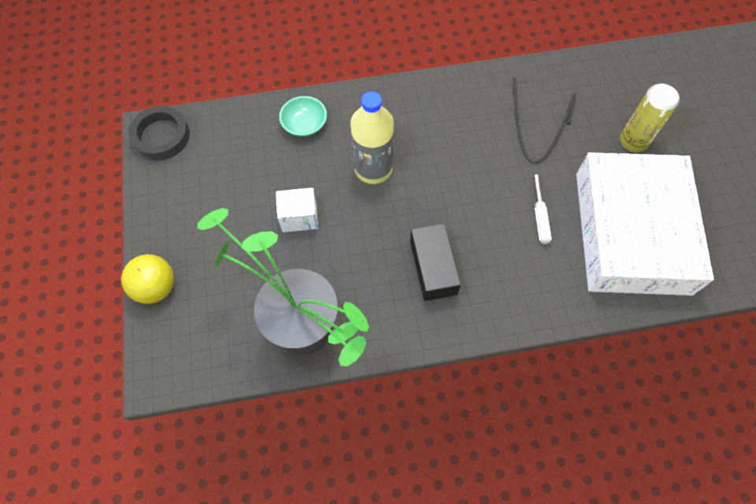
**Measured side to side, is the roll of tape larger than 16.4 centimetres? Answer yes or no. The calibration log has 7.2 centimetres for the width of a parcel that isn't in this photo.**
No.

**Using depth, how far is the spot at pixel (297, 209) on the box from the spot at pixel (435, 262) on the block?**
24.4 centimetres.

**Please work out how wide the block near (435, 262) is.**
6.3 centimetres.

